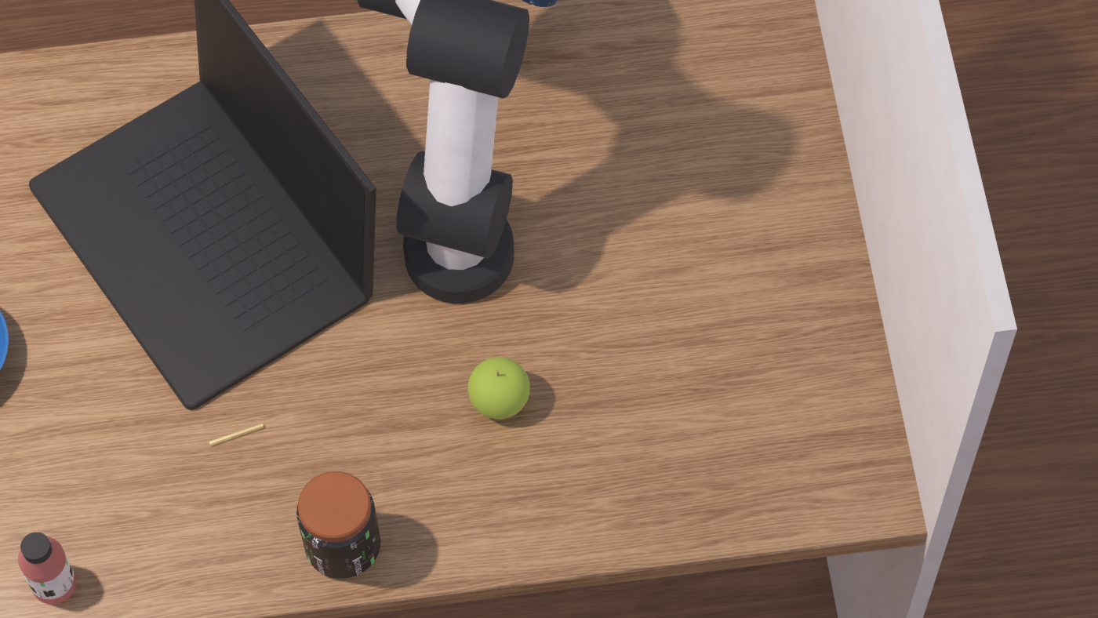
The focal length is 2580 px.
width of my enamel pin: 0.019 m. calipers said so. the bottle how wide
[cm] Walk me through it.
Depth: about 265.3 cm
Opposite edges: (25, 577), (67, 557)
Size in pixels = sqrt((67 - 25)^2 + (577 - 557)^2) = 47 px
Real size = depth * size in pixels / focal length = 265.3 * 47 / 2580 = 4.8 cm
